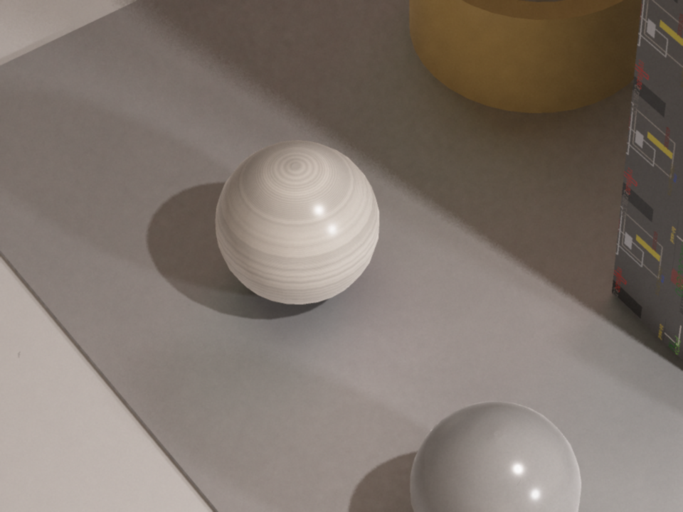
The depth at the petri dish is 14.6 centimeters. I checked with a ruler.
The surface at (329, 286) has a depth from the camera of 95.3 centimeters.
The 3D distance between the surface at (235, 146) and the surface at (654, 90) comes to 19.5 centimeters.
